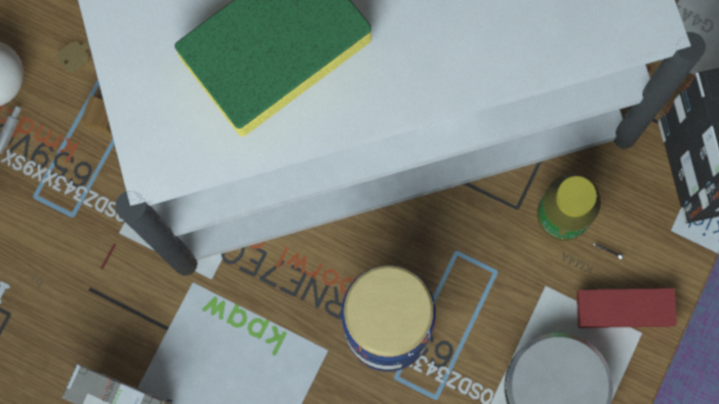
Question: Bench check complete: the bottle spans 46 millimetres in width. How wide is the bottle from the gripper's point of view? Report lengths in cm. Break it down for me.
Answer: Real size ~ 4.6 cm, as given
No estimate is needed, so the answer is 4.6 cm.
